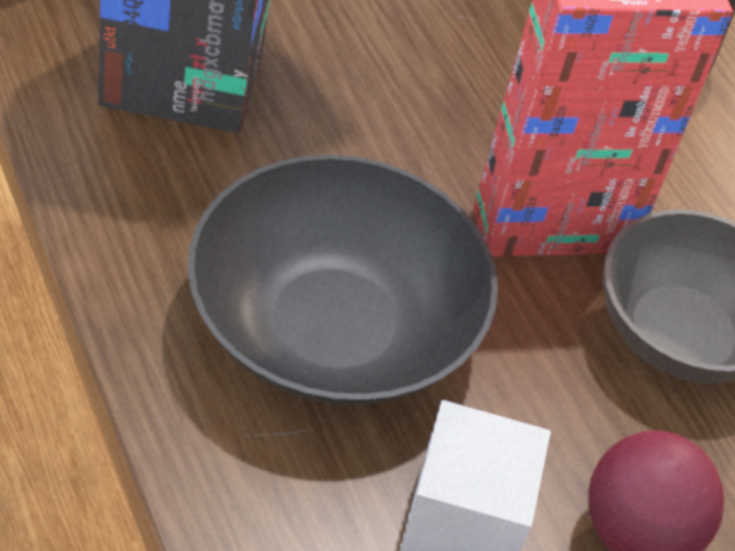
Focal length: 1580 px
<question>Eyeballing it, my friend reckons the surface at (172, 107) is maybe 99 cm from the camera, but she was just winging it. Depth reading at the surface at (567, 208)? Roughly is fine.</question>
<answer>82 cm.</answer>
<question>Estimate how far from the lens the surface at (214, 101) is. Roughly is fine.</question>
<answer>86 cm.</answer>
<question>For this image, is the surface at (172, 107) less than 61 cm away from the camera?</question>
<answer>No.</answer>
